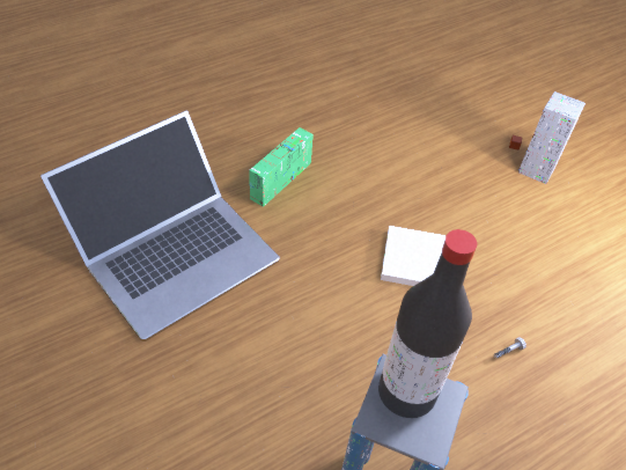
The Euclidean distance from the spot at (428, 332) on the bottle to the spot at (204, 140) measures 41.5 in.
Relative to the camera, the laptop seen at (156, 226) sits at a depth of 55.3 in.
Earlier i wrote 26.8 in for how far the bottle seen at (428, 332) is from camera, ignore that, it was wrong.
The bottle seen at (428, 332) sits 27.1 in from the camera.
